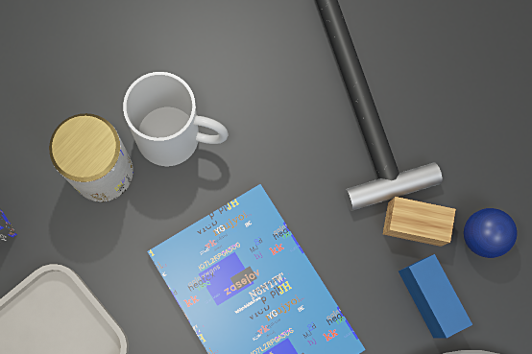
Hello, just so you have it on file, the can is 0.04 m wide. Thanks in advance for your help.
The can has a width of 0.04 m.
